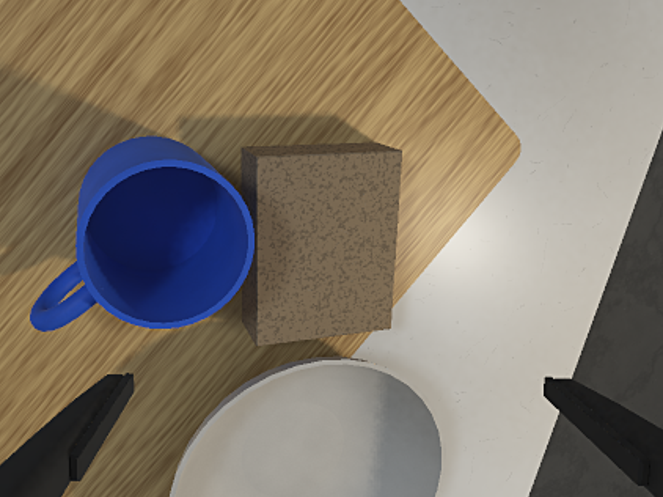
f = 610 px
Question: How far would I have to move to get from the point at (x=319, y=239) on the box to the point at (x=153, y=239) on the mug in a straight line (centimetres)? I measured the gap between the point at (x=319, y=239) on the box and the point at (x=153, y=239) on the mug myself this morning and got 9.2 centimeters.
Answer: 9.2 cm

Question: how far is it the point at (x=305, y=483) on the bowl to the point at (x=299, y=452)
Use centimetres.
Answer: 2.6 cm

